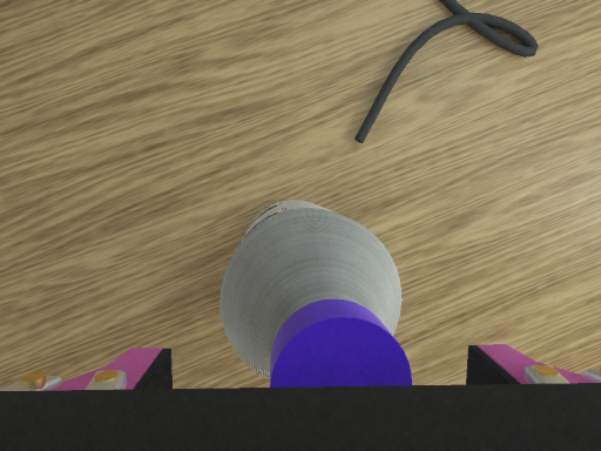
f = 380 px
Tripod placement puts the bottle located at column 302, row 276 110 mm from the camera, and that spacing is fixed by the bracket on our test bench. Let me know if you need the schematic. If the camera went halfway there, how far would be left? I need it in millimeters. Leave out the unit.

55

